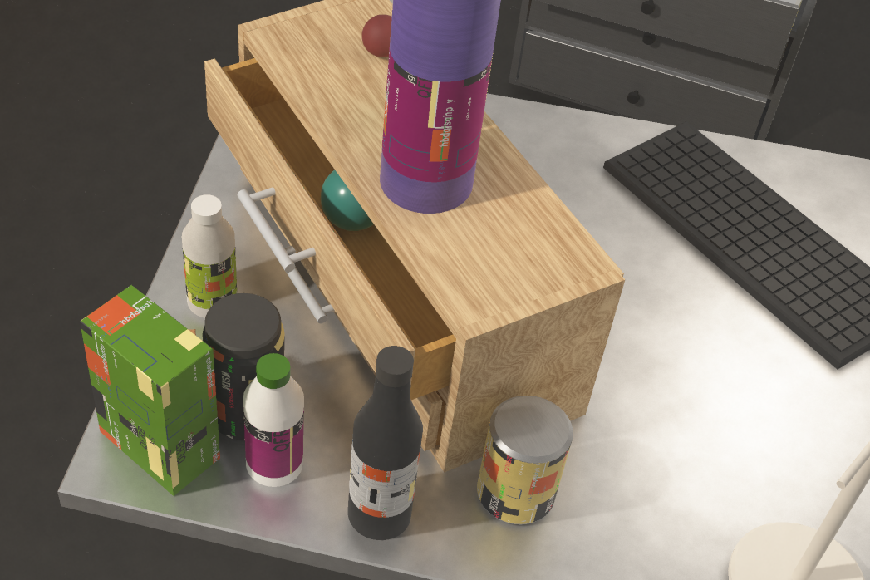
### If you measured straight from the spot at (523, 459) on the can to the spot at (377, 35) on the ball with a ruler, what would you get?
46.2 centimetres

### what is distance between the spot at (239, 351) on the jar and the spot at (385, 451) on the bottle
16.8 centimetres

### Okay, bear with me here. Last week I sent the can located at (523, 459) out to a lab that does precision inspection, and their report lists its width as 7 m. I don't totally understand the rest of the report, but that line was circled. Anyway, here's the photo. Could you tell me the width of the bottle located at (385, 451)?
5.9 centimetres

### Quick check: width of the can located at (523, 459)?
That 7 m doesn't fit this picture. I'd estimate 7 centimetres.

